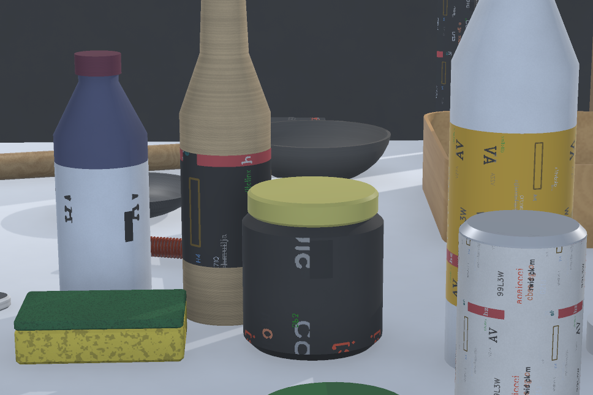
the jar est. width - 3.4 inches.
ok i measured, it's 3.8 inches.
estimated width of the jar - 3.8 inches.
